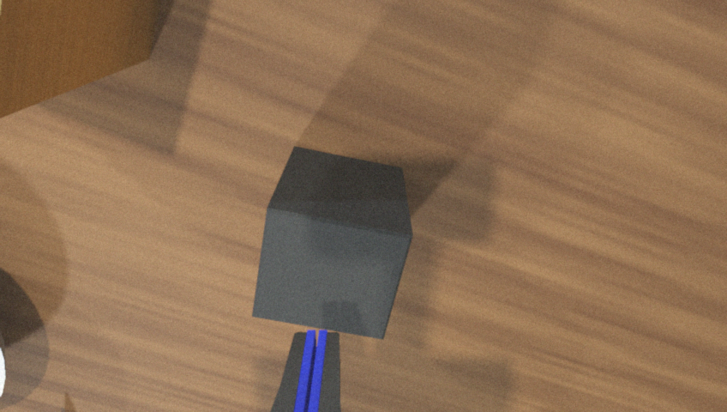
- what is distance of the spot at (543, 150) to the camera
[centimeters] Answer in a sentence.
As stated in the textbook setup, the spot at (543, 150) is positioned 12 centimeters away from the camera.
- The spot at (543, 150) sits 12 centimeters from the camera.
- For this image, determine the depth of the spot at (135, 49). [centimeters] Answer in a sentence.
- The spot at (135, 49) sits 10.3 centimeters from the camera.
